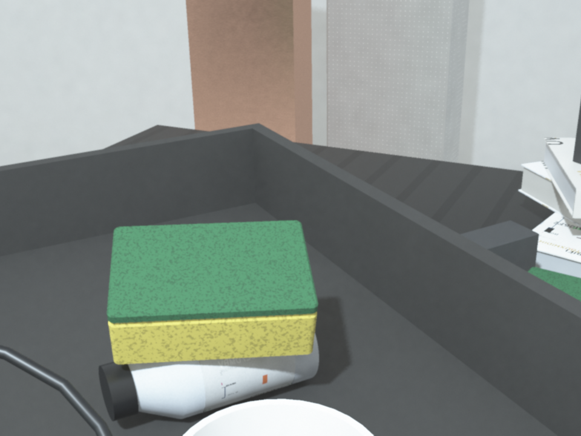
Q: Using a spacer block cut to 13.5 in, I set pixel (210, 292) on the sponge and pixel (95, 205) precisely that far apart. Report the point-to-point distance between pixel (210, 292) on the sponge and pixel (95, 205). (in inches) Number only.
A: 13.5
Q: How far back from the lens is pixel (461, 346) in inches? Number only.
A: 21.3
